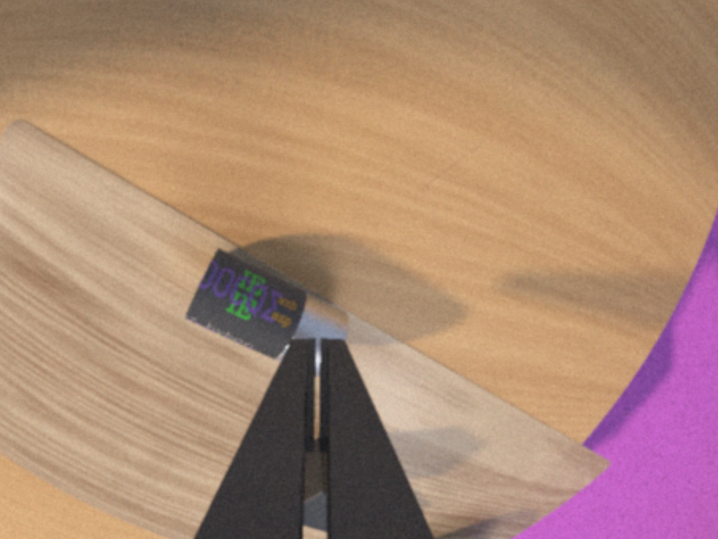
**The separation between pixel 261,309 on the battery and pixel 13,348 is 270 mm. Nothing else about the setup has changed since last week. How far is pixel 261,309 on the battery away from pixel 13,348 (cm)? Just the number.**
27

